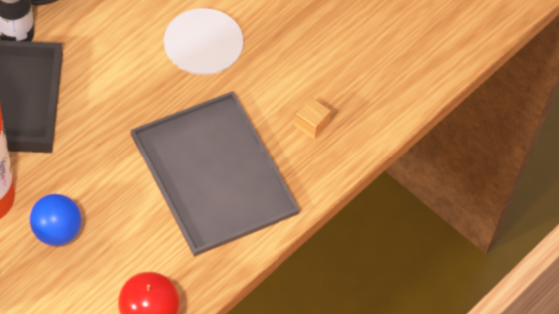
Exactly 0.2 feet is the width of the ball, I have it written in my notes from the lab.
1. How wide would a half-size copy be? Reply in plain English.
That would be 0.1 feet.
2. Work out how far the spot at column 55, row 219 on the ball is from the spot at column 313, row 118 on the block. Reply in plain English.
In the real scene, the spot at column 55, row 219 on the ball and the spot at column 313, row 118 on the block are separated by 1.2 feet, point to point.
